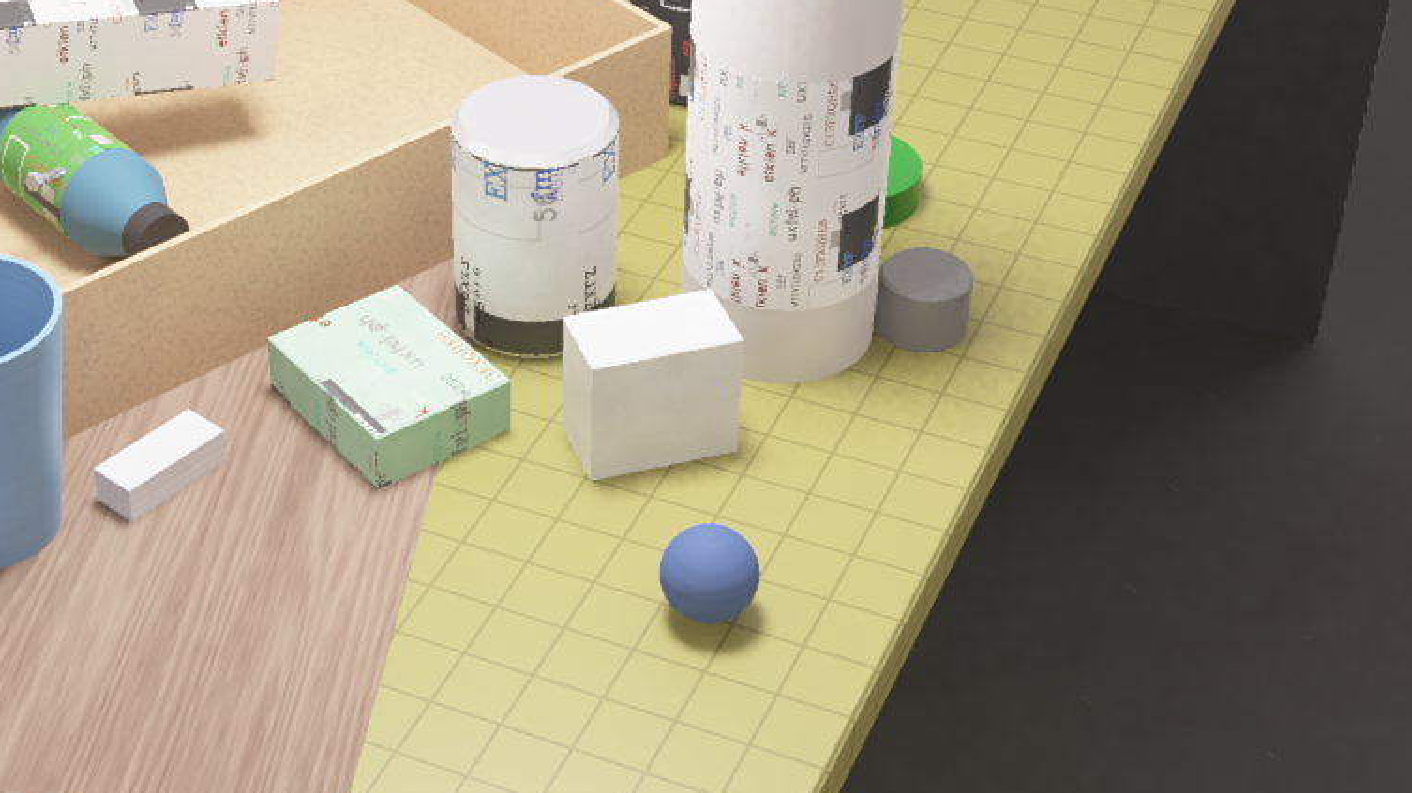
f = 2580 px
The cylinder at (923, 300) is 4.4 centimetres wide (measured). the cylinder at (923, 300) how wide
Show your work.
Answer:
Physical size ≈ 4.4 cm (your figure)
No estimate is needed, so the answer is 4.4 cm.
